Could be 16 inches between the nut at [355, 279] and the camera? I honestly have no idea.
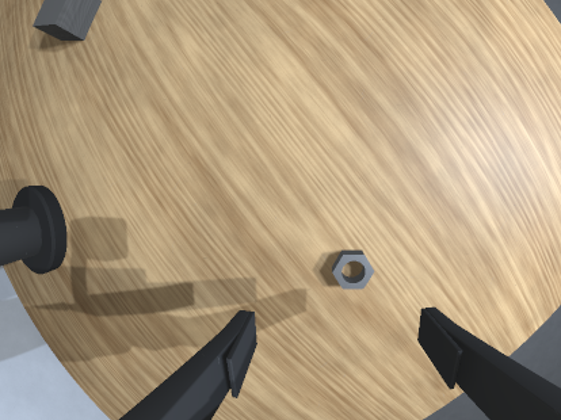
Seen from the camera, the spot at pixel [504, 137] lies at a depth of 7 inches.
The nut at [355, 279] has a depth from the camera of 8 inches.
